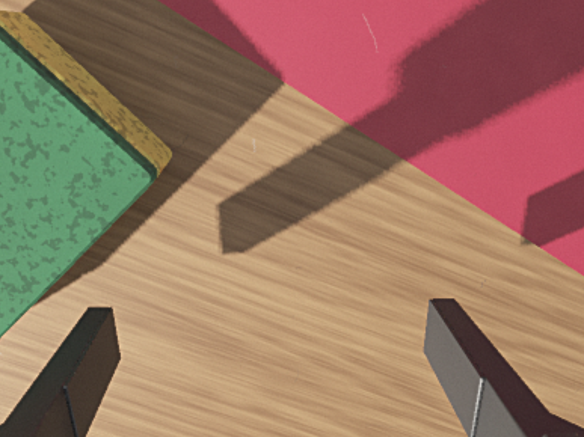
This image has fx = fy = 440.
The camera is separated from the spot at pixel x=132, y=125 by 13.2 centimetres.
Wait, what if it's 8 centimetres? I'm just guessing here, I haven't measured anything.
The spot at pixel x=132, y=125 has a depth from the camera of 13.2 centimetres.
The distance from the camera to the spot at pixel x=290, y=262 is 16.7 centimetres.
